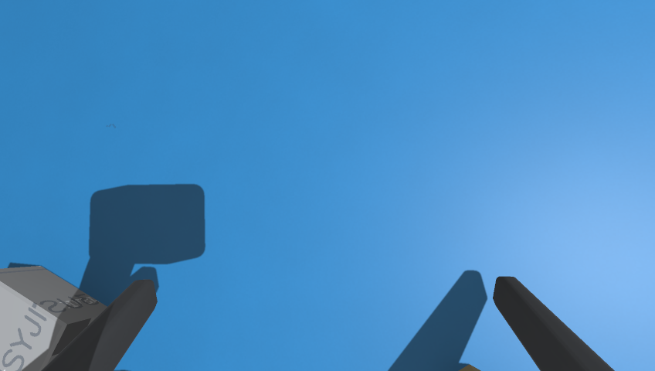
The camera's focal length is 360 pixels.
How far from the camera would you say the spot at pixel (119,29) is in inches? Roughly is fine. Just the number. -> 6
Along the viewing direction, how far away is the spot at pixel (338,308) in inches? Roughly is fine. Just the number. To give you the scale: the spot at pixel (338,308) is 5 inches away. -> 5
